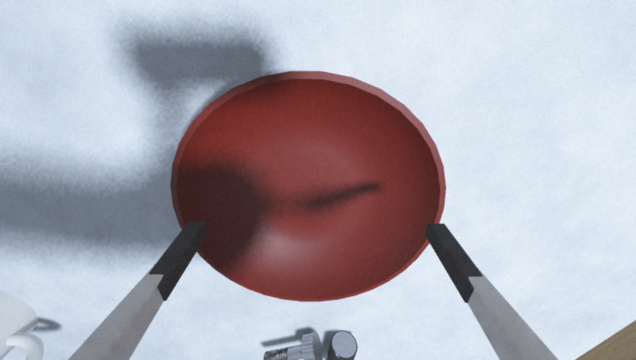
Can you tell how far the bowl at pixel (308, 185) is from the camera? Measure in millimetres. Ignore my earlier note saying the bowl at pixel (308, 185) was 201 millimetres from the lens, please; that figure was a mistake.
154 millimetres

